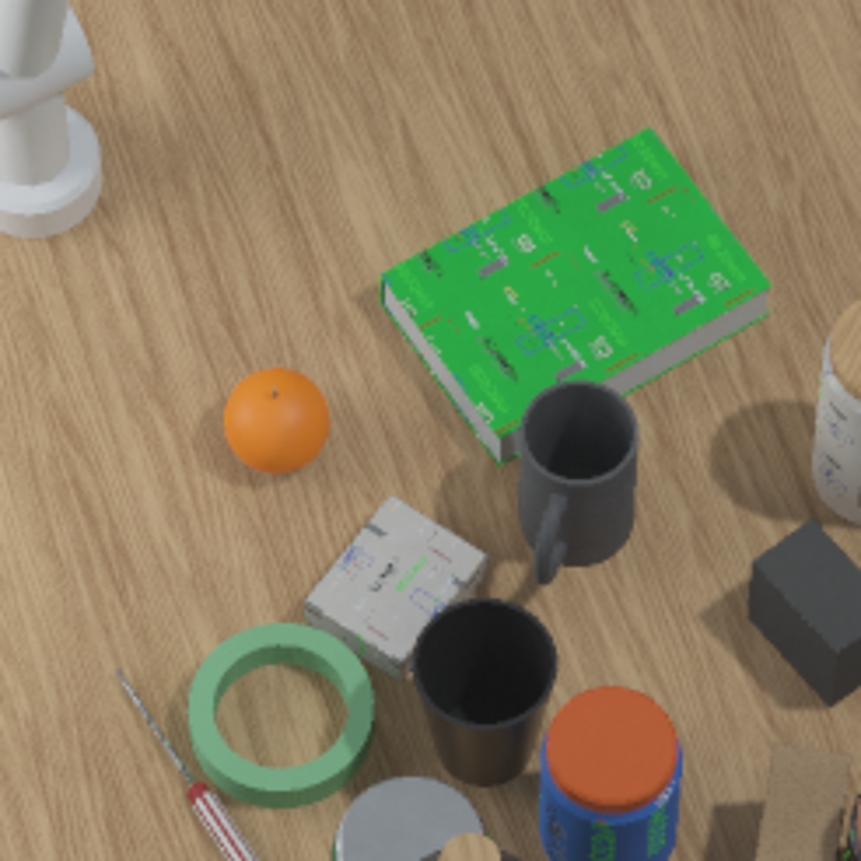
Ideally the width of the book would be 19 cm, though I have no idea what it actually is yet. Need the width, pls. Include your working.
Distance ≈ 320.6 cm
Opposite edges: (523, 198), (630, 390)
Size in the image = sqrt((630 - 523)^2 + (390 - 198)^2) = 220 px
Focal length ≈ 5550 px
Actual size = distance * size in the image / focal length = 320.6 * 220 / 5550 = 12.7 cm
